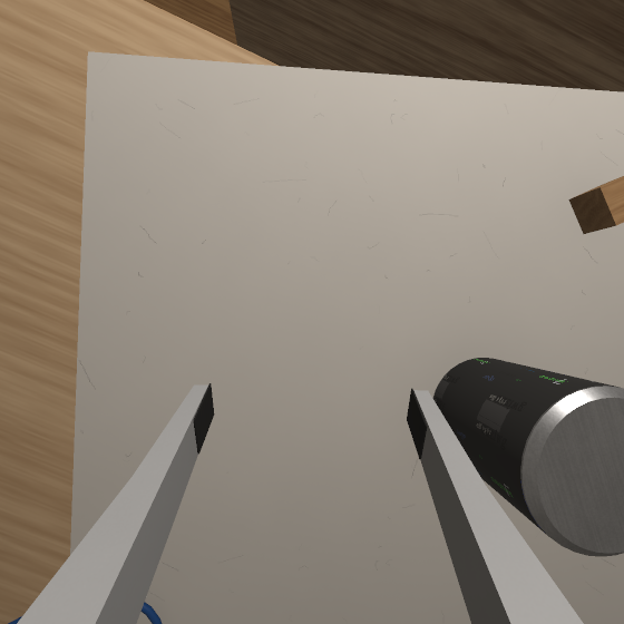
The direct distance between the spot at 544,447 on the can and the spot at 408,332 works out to 12 cm.
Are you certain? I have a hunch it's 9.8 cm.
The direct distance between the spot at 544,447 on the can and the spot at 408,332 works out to 12 cm.
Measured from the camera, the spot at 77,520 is 25.1 cm away.
